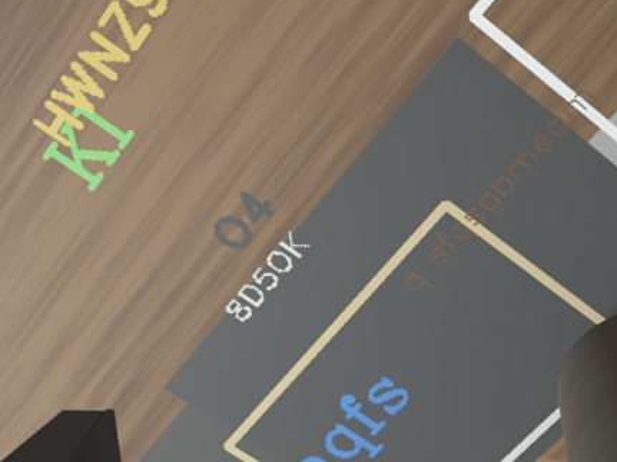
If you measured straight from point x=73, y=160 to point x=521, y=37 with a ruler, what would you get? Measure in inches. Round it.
5 inches.

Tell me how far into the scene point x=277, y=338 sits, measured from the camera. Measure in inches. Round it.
10 inches.

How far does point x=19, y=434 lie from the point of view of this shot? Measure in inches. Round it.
11 inches.

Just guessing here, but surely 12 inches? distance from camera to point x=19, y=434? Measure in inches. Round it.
11 inches.

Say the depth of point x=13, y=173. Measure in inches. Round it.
10 inches.

